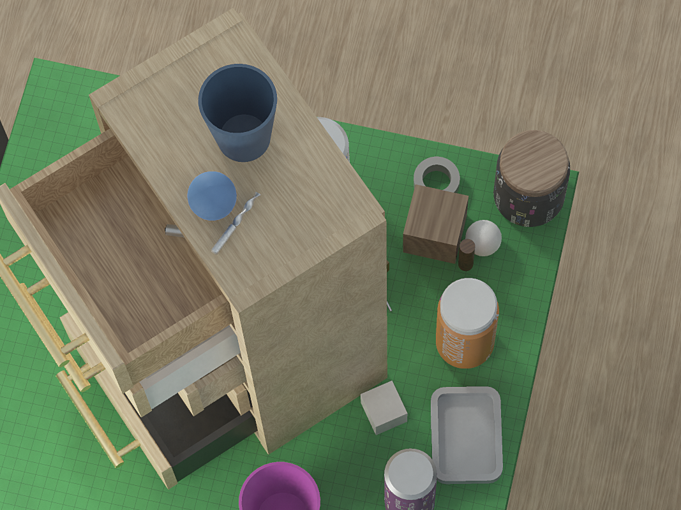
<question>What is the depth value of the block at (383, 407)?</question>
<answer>7.6 ft</answer>
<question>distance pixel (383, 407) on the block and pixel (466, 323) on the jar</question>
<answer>0.5 ft</answer>
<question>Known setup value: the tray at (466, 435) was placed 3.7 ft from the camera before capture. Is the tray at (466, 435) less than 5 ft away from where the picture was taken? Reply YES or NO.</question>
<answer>YES</answer>
